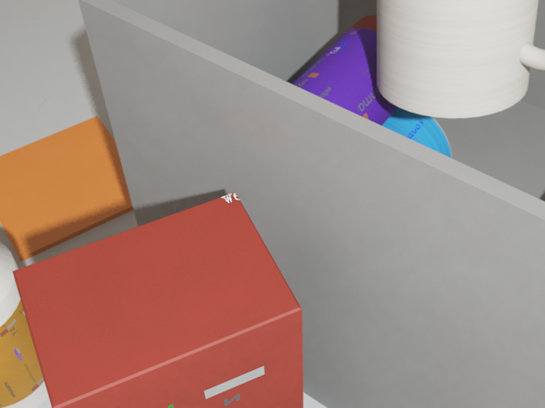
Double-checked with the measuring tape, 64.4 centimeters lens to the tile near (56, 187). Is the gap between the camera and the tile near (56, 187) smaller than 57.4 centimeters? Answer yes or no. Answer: No
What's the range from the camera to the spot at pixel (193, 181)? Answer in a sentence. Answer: In camera coordinates, the spot at pixel (193, 181) has a depth of 42.8 centimeters.
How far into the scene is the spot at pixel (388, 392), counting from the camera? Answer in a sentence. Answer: The camera is separated from the spot at pixel (388, 392) by 44.6 centimeters.
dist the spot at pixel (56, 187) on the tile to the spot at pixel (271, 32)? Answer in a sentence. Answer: The Euclidean distance from the spot at pixel (56, 187) on the tile to the spot at pixel (271, 32) measures 23.4 centimeters.
